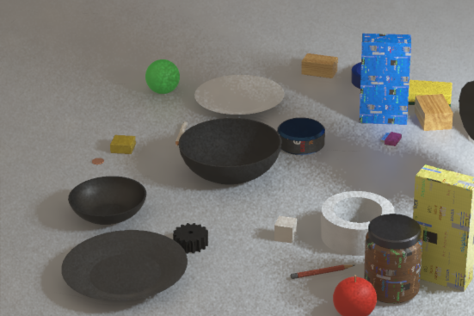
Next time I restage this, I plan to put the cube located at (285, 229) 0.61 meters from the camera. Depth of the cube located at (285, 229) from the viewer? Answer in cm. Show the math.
True size ≈ 3.5 cm
Opposite edges: (274, 228), (296, 230)
Size in pixels = √((296 - 274)² + (230 - 228)²) = 22 px
Focal length ≈ 1210 px
Distance from the camera = focal length × true size / size in pixels = 1210 × 3.5 / 22 = 192.5 cm
